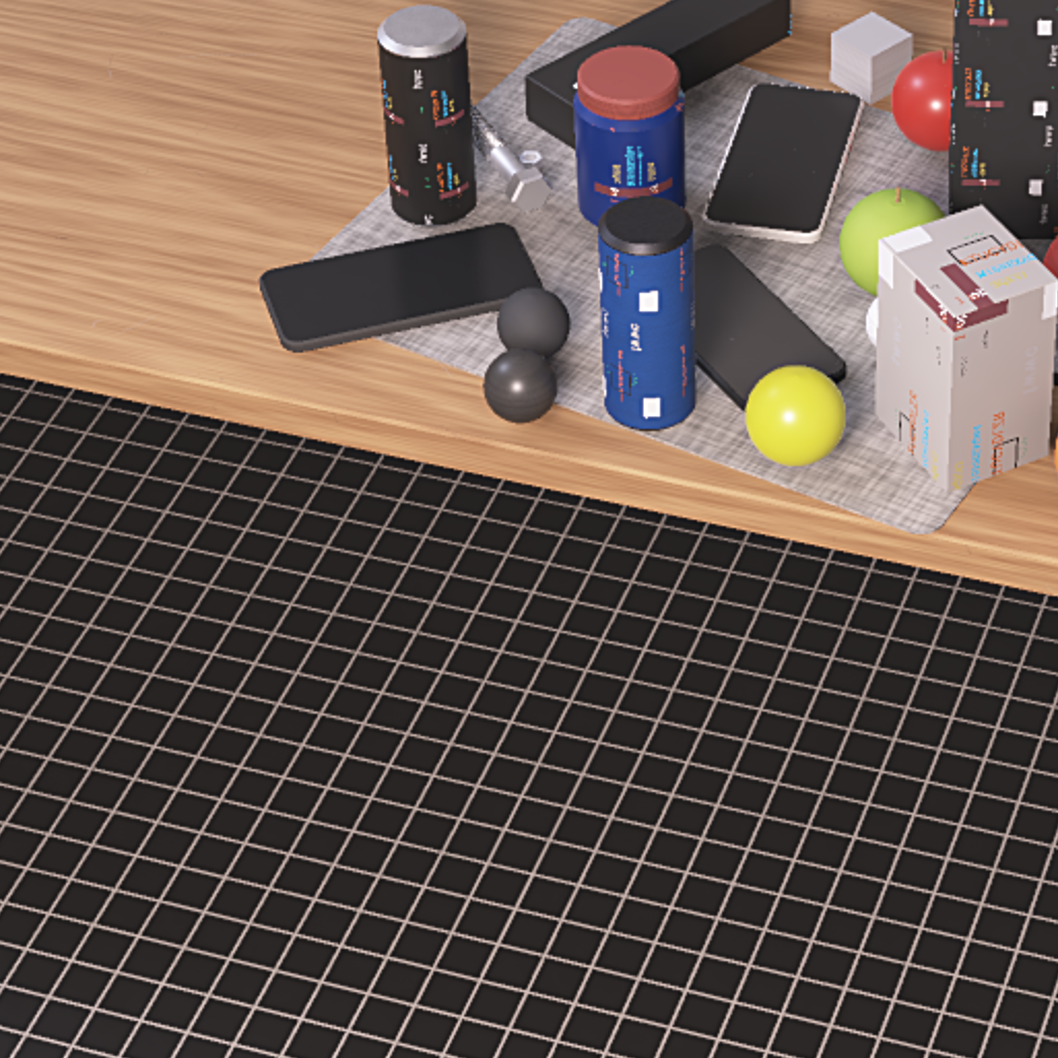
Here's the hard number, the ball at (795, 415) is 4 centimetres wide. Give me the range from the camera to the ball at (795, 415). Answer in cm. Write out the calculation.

Real span = 4.0 cm, as given
Opposite edges: (747, 415), (844, 415)
Span in pixels = 844 - 747 = 97 px
Focal length ≈ 3610 px
Depth = focal length · real span / span in pixels = 3610 · 4.0 / 97 = 148.9 cm
